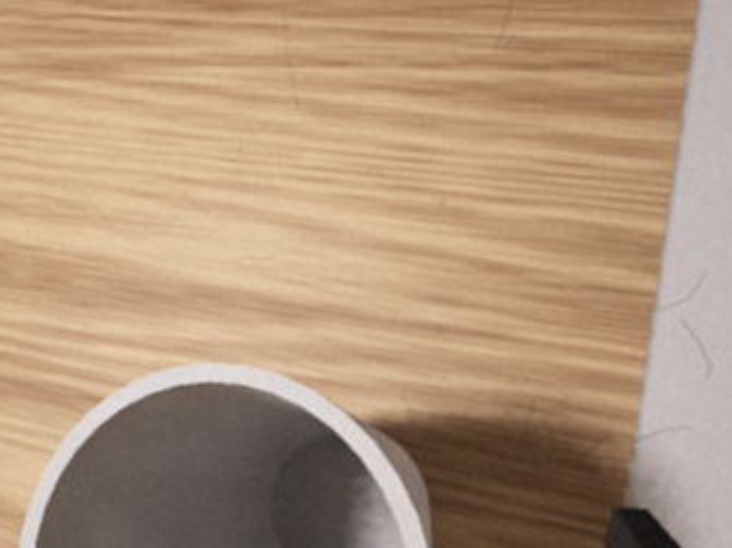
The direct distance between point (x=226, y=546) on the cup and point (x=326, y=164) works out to 12 centimetres.
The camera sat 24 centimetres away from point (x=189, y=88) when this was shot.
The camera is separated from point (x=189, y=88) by 24 centimetres.
